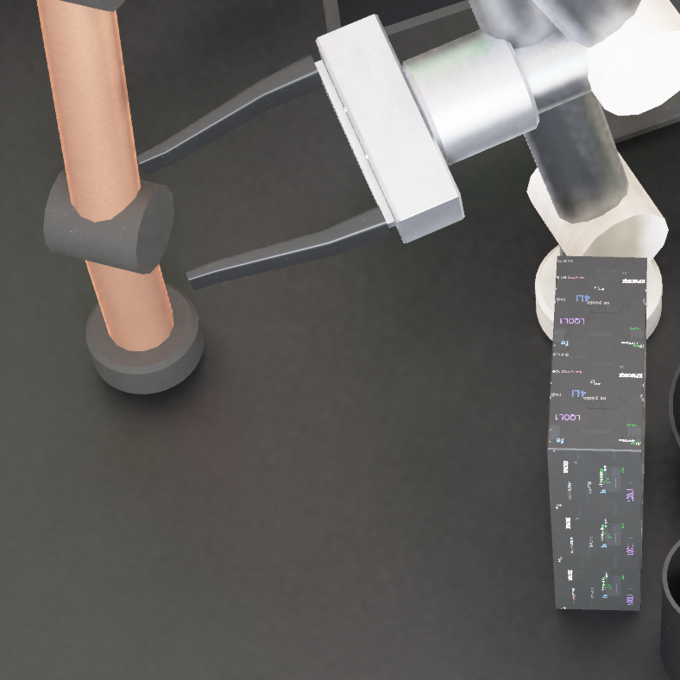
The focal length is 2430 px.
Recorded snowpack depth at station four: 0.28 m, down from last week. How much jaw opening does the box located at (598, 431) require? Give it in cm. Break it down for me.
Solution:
Depth ≈ 151.3 cm
Endpoints: (548, 431), (644, 434)
Size in the image = sqrt((644 - 548)^2 + (434 - 431)^2) = 96 px
Physical size = depth * size in the image / focal length = 151.3 * 96 / 2430 = 6.0 cm
